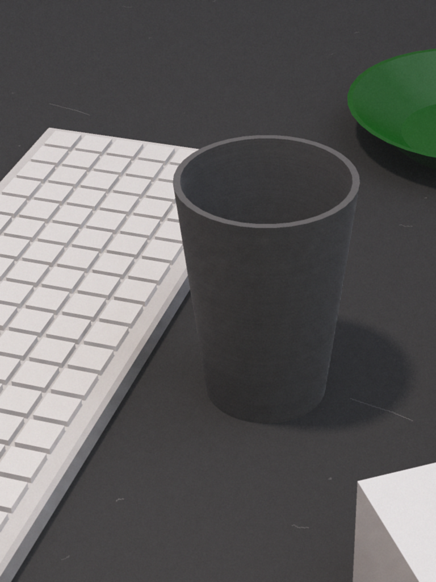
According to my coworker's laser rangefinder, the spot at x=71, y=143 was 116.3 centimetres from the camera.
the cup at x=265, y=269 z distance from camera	83 centimetres
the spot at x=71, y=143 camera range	116.3 centimetres
